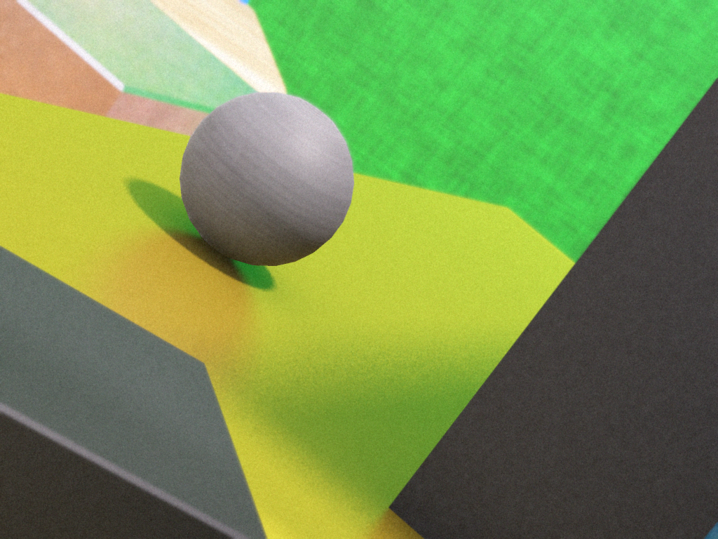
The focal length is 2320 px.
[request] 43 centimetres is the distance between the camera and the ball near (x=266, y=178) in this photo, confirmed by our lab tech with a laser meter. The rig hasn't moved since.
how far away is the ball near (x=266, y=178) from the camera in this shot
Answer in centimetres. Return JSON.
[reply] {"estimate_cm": 43}
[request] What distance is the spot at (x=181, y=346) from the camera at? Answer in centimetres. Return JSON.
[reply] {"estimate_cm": 38}
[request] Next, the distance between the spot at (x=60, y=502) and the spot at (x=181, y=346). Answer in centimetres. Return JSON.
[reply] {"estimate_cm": 12.2}
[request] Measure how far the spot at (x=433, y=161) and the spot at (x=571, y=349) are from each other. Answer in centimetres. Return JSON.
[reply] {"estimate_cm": 246.7}
